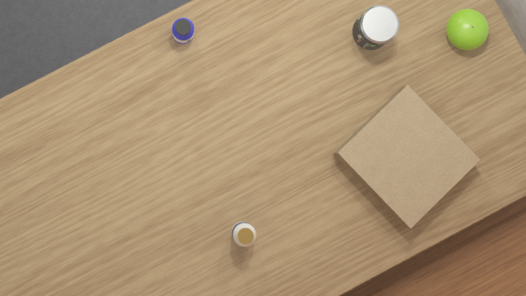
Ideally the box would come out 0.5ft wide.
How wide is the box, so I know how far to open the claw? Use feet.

0.7ft

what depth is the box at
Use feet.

6.7ft

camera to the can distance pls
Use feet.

6.6ft

